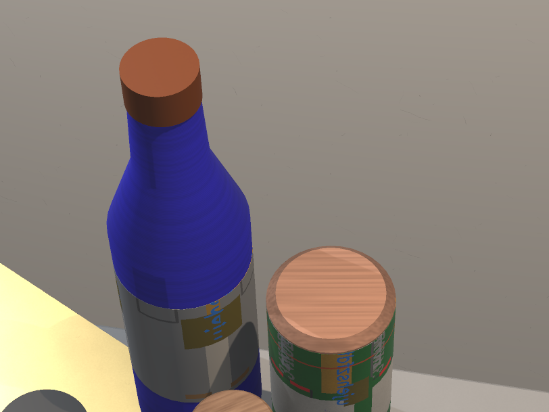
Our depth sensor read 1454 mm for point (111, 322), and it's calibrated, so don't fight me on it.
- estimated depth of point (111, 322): 1454 mm
